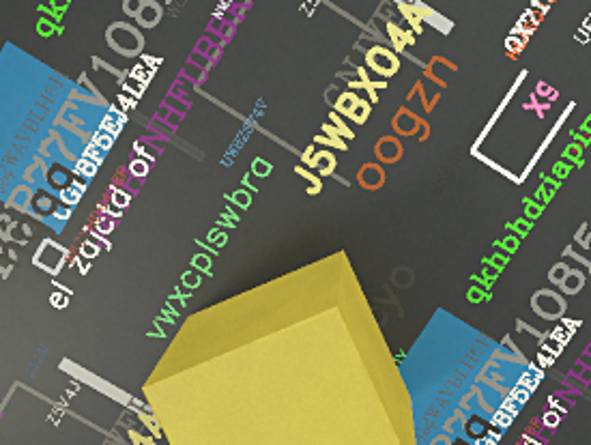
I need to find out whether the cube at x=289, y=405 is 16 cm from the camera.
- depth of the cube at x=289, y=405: 21.5 cm.
